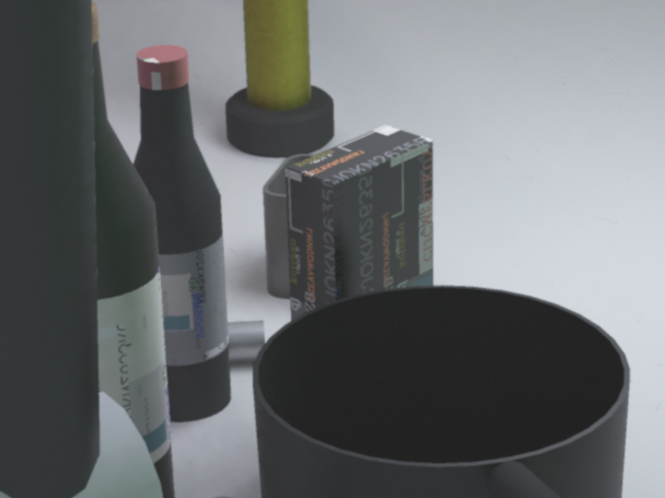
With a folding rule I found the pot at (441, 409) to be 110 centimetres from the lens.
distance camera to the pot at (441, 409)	110 centimetres
